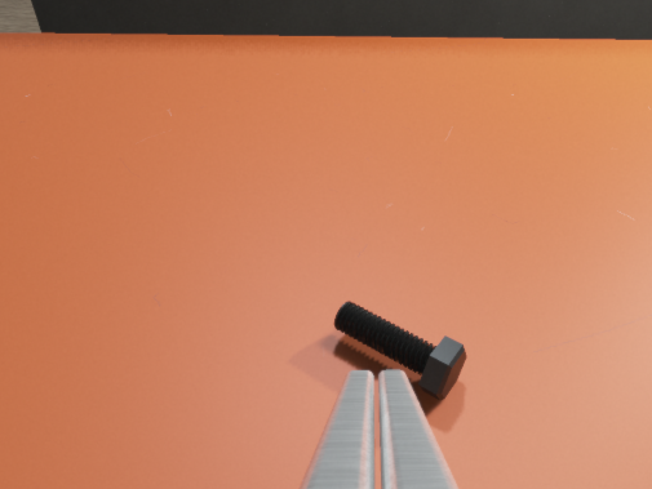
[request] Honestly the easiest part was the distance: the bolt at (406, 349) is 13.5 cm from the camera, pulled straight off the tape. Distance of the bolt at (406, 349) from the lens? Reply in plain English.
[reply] 13.5 cm from the camera.
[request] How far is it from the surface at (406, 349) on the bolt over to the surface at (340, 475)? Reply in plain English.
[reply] I get 7 cm.
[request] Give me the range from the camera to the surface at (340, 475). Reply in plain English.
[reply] Depth: 6.8 cm.
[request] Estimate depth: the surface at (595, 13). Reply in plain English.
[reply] 54.6 cm.
